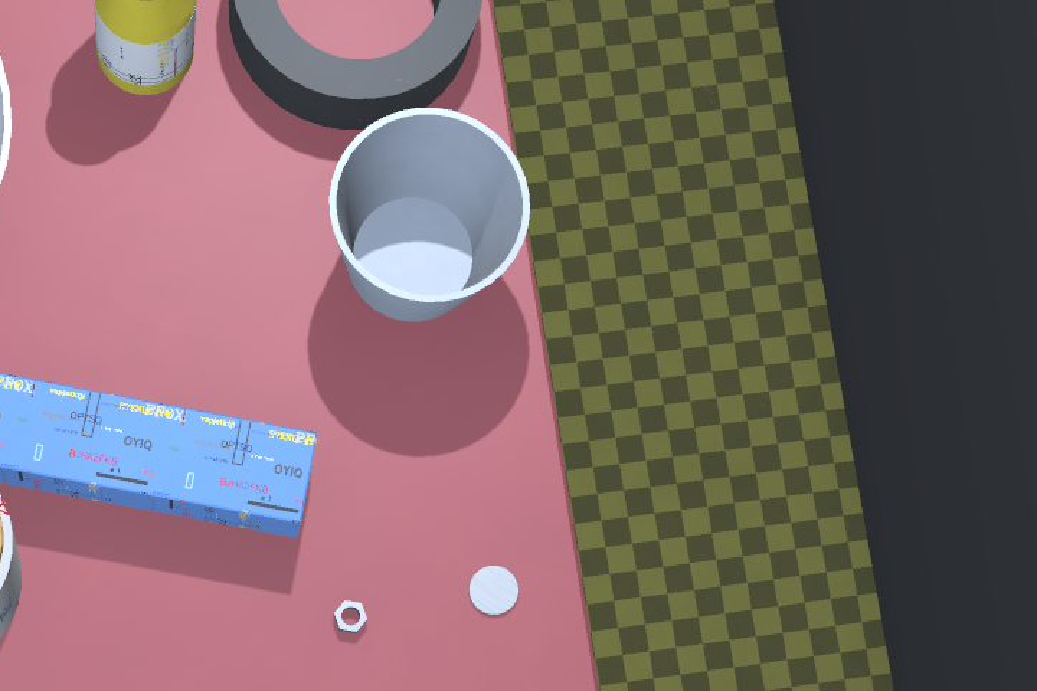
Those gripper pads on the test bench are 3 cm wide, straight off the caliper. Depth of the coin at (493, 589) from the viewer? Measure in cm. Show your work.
Real span: about 2.2 cm
Opposite edges: (468, 590), (517, 590)
Span in pixels = 517 - 468 = 49 px
Focal length: about 3220 px
Distance = focal length * real span / span in pixels = 3220 * 2.2 / 49 = 144.6 cm
